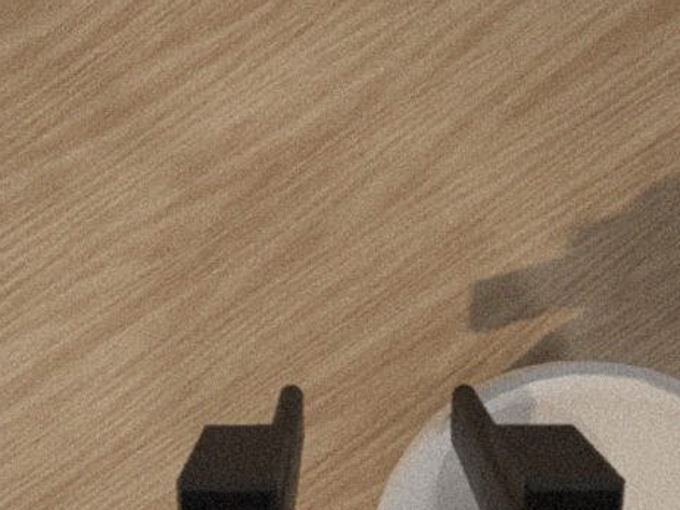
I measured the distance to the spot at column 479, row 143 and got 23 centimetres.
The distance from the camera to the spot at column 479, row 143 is 23 centimetres.
